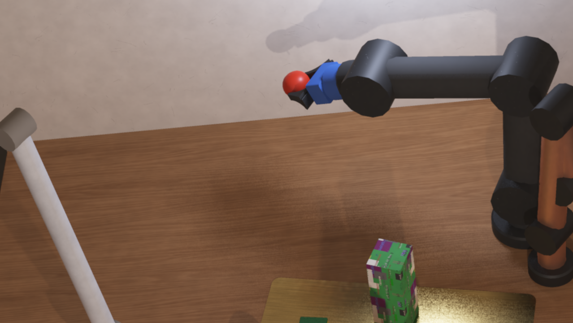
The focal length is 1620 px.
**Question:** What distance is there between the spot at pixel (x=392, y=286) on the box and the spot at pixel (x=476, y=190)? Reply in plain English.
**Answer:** The segment joining the spot at pixel (x=392, y=286) on the box and the spot at pixel (x=476, y=190) has a length of 1.5 ft.

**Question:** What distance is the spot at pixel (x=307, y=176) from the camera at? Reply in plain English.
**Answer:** In camera coordinates, the spot at pixel (x=307, y=176) has a depth of 11.9 ft.

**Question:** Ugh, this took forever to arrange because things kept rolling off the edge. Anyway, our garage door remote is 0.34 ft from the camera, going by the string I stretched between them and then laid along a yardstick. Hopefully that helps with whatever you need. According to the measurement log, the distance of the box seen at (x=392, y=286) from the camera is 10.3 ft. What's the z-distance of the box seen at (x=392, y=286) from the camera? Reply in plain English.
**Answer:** The camera depth at the box seen at (x=392, y=286) is 10.3 ft.

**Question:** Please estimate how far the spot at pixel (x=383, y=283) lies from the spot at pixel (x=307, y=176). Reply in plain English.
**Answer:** Measured point to point, the spot at pixel (x=383, y=283) and the spot at pixel (x=307, y=176) are 1.7 ft apart.

